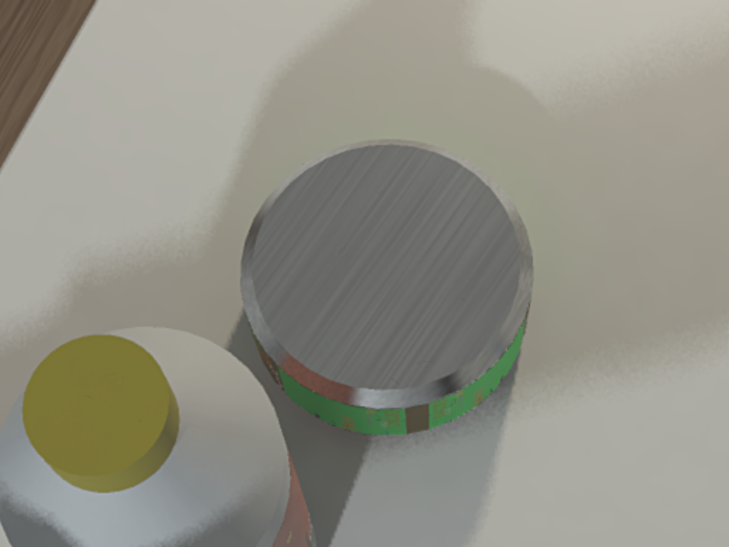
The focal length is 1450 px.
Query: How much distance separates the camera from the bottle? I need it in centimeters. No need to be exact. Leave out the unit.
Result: 30
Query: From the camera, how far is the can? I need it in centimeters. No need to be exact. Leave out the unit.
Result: 41
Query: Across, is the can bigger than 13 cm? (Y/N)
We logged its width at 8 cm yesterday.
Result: N
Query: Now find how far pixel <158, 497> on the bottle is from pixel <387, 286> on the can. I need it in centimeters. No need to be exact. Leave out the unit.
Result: 13
